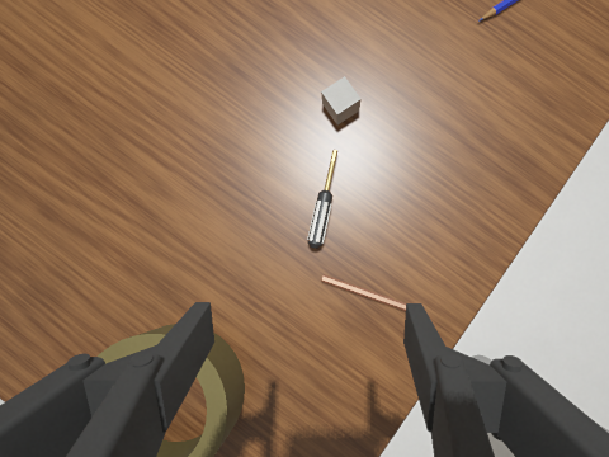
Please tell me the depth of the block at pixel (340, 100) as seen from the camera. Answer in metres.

About 0.301 m.

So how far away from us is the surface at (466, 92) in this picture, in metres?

About 0.315 m.

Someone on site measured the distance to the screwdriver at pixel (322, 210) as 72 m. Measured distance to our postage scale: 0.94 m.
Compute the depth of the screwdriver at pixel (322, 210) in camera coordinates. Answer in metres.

That 72 m doesn't fit this picture. I'd estimate 0.303 m.

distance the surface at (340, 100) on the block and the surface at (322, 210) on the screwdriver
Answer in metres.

About 0.087 m.

